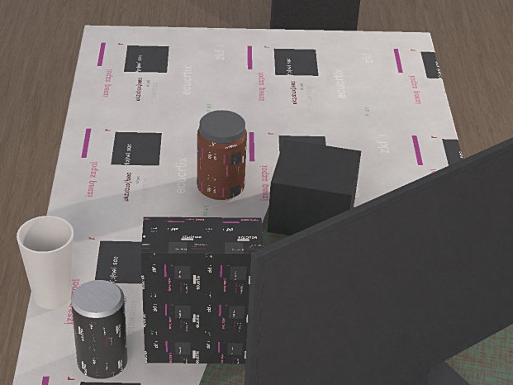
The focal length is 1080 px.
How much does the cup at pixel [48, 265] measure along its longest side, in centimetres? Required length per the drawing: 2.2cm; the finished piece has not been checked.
12.7cm
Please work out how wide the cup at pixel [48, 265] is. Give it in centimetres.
6.4cm
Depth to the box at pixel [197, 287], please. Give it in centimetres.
132.2cm
